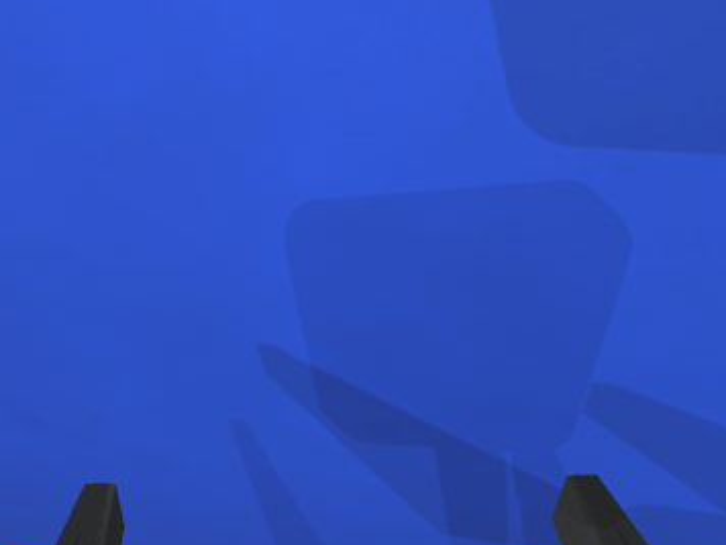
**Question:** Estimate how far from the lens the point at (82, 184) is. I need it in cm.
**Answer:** ~12 cm

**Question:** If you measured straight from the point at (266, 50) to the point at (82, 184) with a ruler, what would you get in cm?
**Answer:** ~4.9 cm

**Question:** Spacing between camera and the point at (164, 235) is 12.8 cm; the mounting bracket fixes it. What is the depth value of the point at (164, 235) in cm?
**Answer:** 12.8 cm

